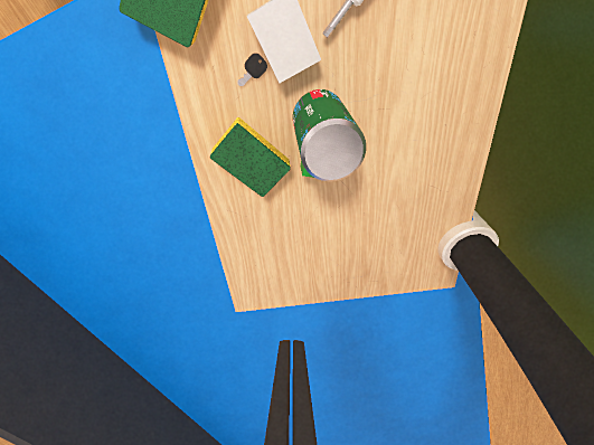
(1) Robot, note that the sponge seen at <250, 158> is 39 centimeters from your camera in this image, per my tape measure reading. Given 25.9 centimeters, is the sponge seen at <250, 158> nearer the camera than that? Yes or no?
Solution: No
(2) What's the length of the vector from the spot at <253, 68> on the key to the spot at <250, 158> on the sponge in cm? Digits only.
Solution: 9.1
